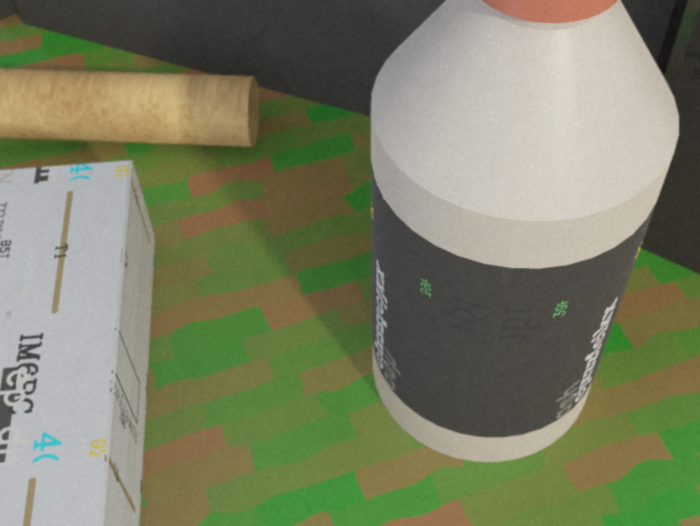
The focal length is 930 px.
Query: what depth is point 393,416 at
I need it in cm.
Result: Approximately 27.3 cm
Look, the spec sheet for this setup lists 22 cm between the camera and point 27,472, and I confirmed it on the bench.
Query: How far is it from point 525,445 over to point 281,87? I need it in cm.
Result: Approximately 16.9 cm
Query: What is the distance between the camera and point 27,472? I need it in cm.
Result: 22 cm
